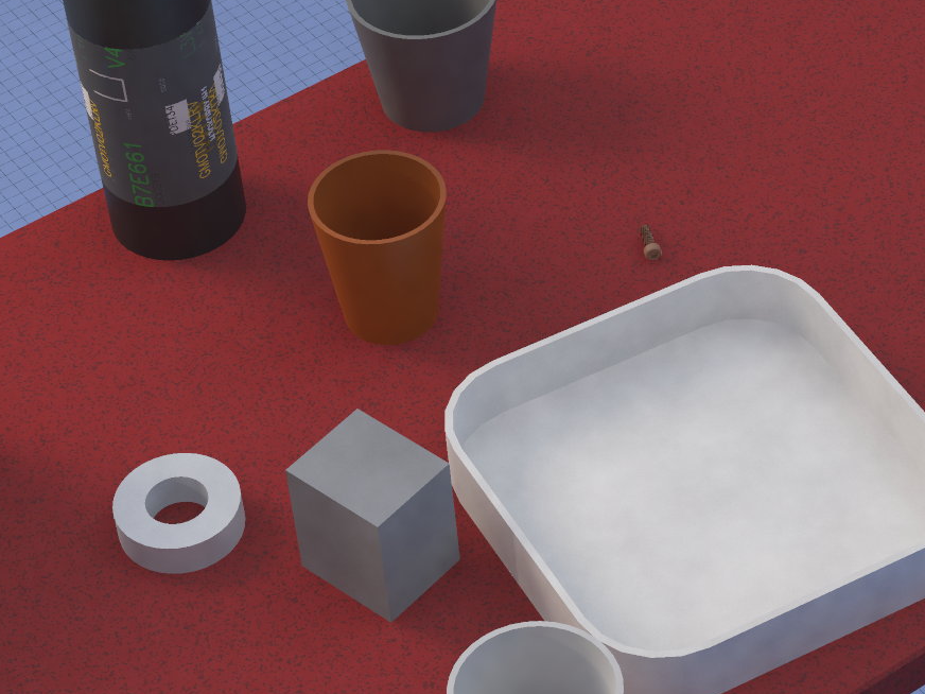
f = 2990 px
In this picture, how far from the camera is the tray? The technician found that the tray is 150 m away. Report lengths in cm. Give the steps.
150 m can't be right, so I'll go by the picture.
Physical span ~ 21.9 cm
Edges: (510, 572), (902, 388)
Span in the image = sqrt((902 - 510)**2 + (572 - 388)**2) = 433 px
Distance = focal length * physical span / span in the image = 2990 * 21.9 / 433 = 151.2 cm
